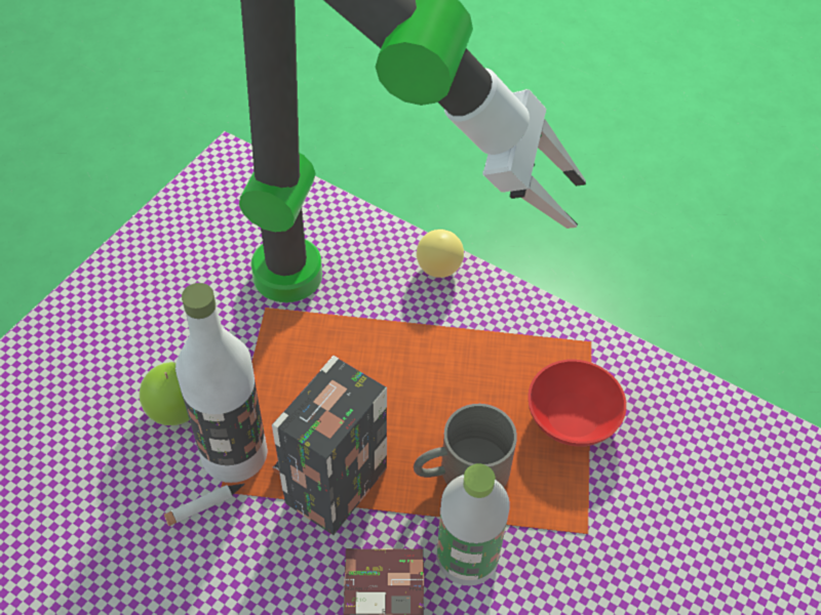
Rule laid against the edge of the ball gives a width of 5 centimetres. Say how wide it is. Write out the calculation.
Real span ≈ 5.0 cm (given)
So the width is 5.0 cm.
